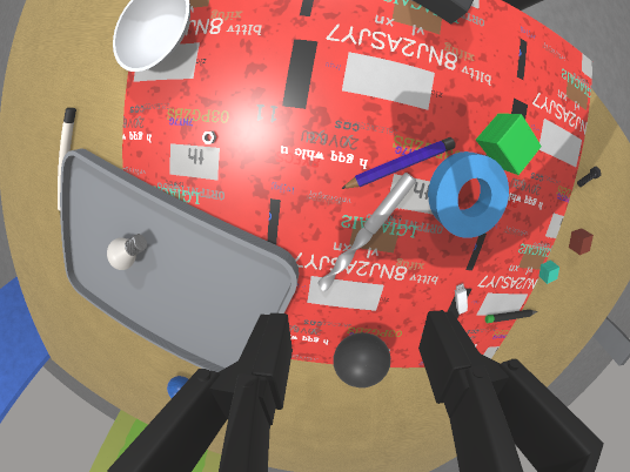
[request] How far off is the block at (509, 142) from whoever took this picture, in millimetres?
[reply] 144 millimeters.
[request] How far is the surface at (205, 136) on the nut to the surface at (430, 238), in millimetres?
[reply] 205 millimeters.
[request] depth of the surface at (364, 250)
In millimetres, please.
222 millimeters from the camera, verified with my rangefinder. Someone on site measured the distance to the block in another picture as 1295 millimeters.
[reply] 222 millimeters.
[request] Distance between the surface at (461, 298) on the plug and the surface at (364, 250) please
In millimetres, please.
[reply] 114 millimeters.
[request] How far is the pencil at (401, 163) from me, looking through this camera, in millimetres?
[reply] 182 millimeters.
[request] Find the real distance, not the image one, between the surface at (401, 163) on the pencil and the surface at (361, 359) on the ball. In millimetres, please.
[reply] 168 millimeters.
